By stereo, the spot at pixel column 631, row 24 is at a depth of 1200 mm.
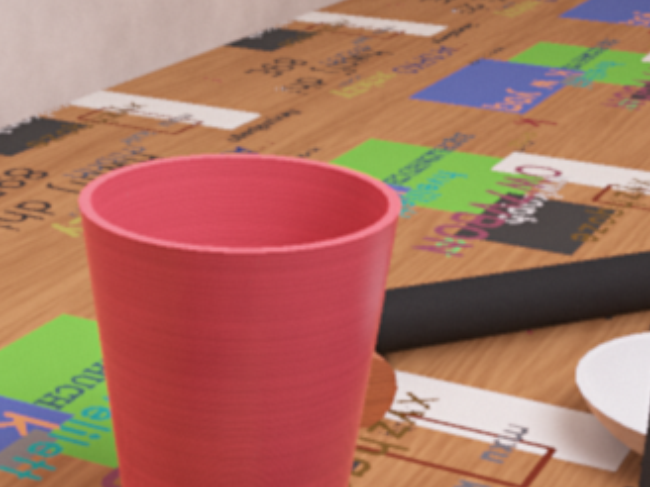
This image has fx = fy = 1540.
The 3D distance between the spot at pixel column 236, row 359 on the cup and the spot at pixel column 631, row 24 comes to 881 mm.
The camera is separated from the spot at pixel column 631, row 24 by 1200 mm.
